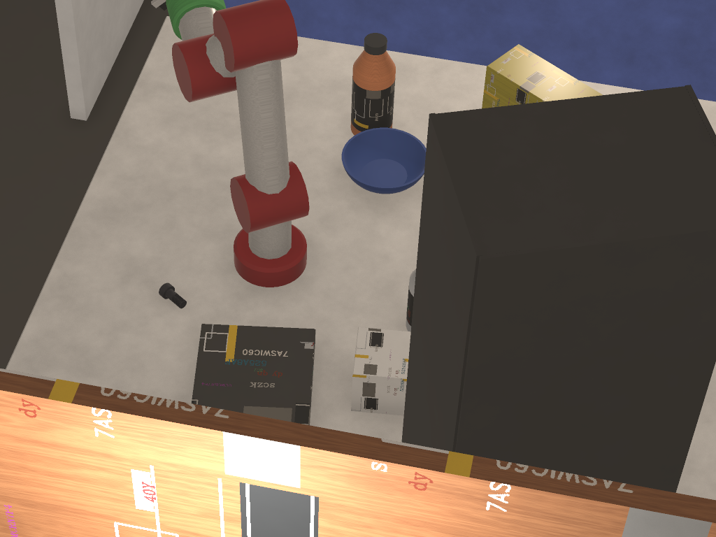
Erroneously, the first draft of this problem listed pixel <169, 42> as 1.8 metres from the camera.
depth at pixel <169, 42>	2.33 metres
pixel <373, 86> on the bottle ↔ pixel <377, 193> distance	0.14 metres
